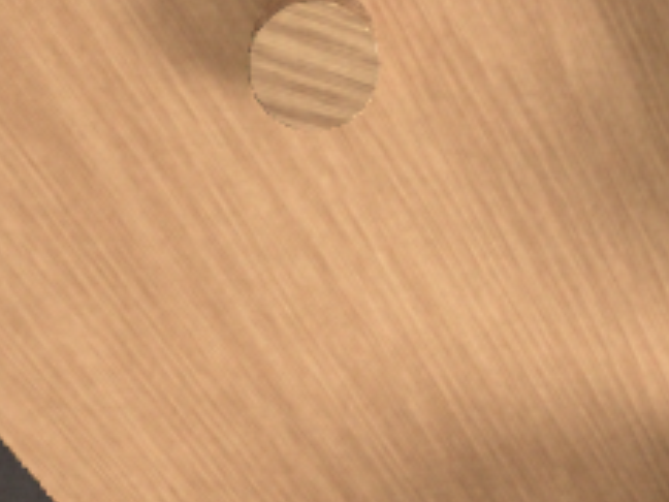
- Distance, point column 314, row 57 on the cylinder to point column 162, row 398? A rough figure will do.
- 12 centimetres
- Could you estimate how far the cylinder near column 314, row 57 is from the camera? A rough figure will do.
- 27 centimetres
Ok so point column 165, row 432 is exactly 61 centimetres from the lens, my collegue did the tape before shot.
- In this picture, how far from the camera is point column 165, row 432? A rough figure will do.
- 61 centimetres
